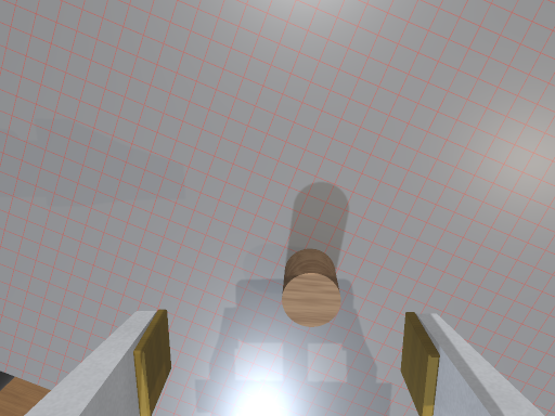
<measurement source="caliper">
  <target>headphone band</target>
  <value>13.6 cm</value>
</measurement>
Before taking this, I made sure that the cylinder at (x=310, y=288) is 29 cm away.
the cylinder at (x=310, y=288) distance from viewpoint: 29 cm
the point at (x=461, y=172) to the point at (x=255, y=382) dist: 24.4 cm
